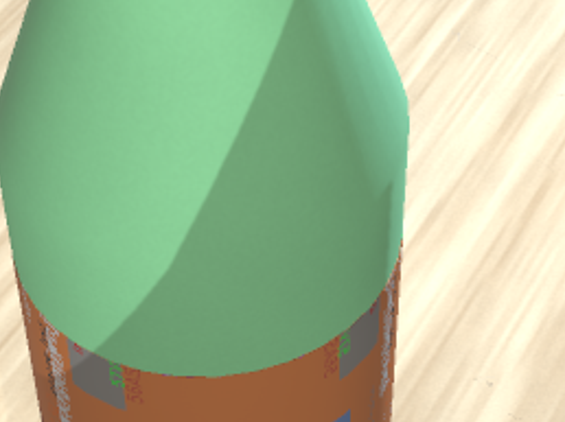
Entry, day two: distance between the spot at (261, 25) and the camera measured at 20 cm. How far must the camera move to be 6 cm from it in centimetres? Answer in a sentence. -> That would be 14 cm.
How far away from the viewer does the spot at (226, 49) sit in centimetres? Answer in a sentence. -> It's 20 cm away.
